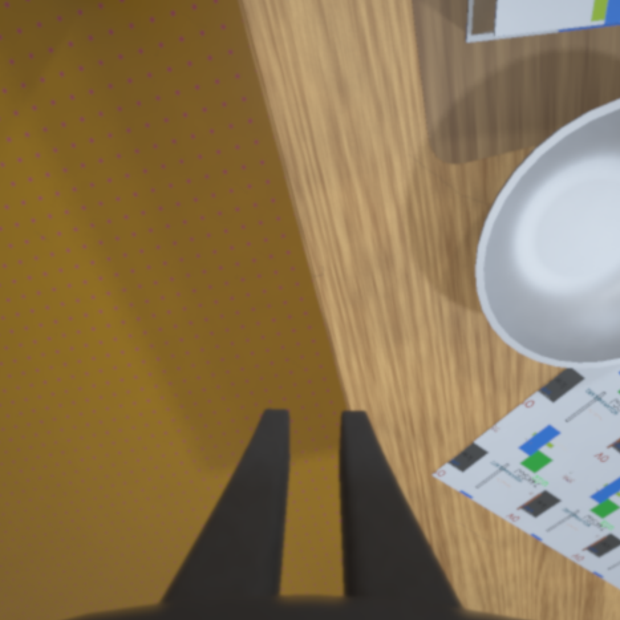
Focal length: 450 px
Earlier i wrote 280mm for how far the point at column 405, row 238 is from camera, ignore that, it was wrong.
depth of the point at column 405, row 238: 201mm
